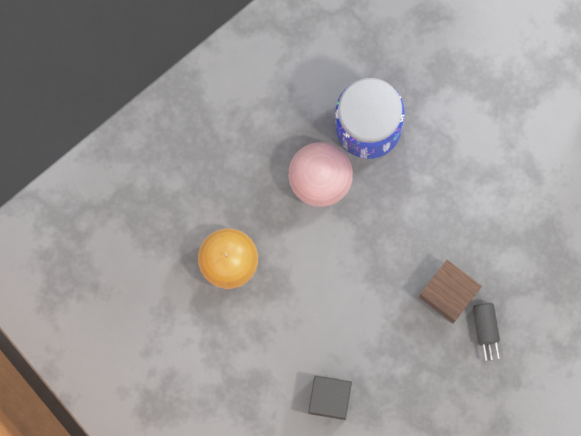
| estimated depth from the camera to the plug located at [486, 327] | 2.3 metres |
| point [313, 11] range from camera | 2.4 metres |
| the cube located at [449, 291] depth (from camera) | 2.3 metres |
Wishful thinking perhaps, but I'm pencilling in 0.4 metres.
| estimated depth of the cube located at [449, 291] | 2.3 metres |
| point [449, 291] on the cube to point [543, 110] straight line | 0.2 metres |
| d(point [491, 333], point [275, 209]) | 0.3 metres |
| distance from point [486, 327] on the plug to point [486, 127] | 0.2 metres |
